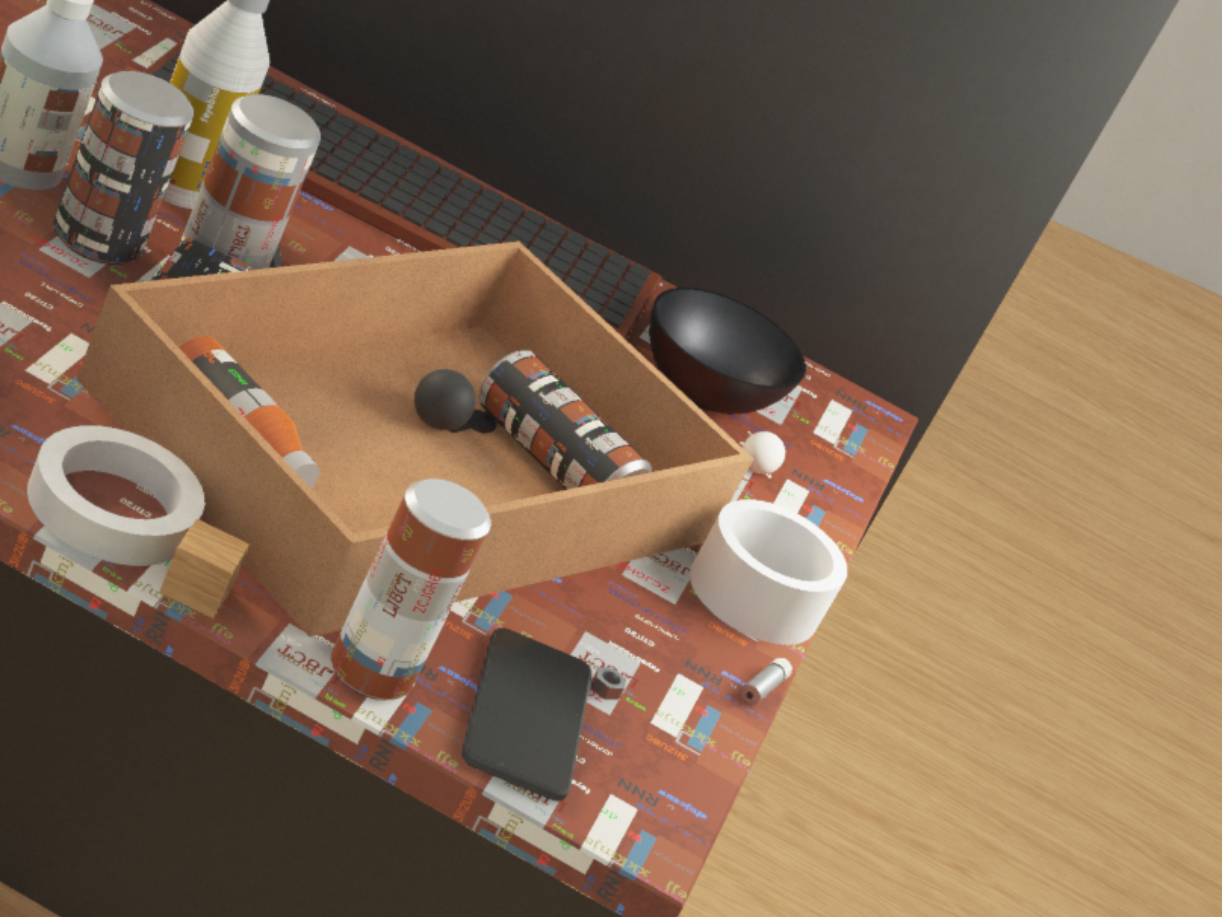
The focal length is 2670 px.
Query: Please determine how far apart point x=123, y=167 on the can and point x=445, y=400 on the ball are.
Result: approx. 0.9 feet
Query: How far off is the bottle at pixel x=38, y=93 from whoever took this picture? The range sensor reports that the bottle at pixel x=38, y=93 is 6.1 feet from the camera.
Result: 6.1 feet
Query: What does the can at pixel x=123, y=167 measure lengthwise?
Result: approx. 0.4 feet
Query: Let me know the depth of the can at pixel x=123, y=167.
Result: approx. 6 feet
